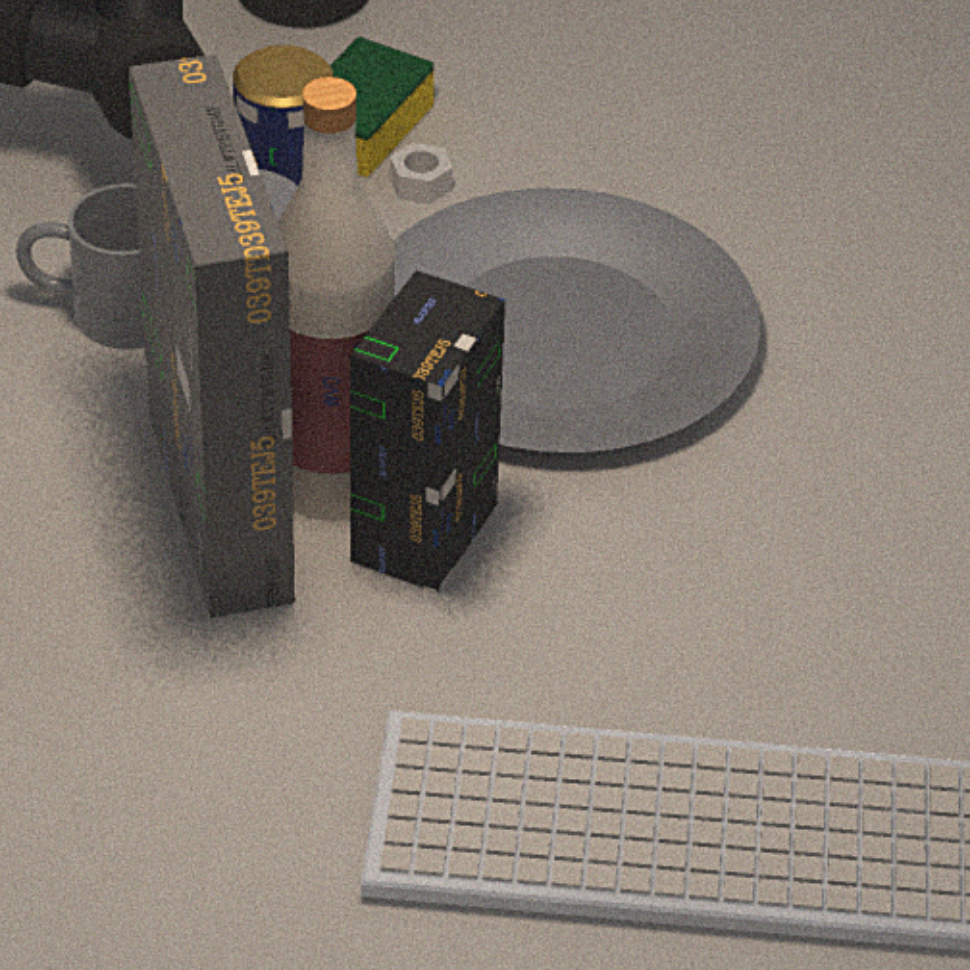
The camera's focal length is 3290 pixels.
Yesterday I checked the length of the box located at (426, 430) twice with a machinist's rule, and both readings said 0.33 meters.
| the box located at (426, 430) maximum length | 0.33 meters |
